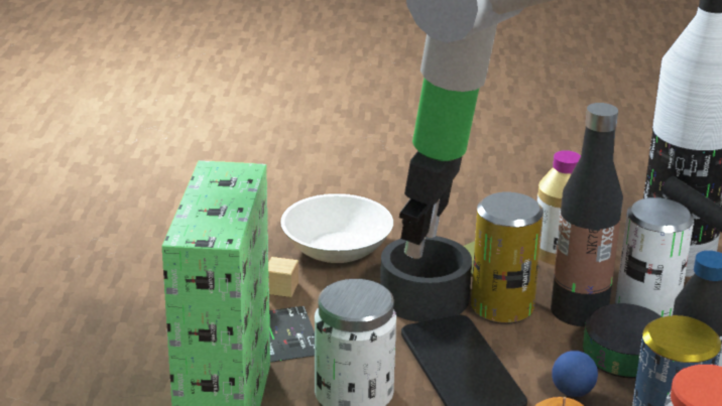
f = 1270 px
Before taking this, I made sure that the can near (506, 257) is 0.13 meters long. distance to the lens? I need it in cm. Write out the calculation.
True span ≈ 13.0 cm, as given
Endpoints: (500, 323), (511, 193)
Span in pixels = √((511 - 500)² + (323 - 193)²) = 130 px
Depth = focal length × true span / span in pixels = 1270 × 13.0 / 130 = 127.0 cm
